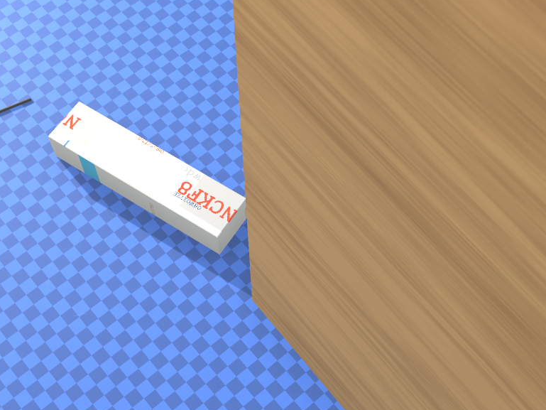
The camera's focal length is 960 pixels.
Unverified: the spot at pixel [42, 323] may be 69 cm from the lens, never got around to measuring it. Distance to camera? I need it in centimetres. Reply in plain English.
The camera depth at the spot at pixel [42, 323] is 86.2 cm.

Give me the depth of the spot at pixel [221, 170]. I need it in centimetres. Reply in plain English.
The distance between the lens and the spot at pixel [221, 170] is 93.3 cm.

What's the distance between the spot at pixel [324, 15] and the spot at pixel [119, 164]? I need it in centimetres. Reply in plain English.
A straight line from the spot at pixel [324, 15] to the spot at pixel [119, 164] would be 50.1 cm long.

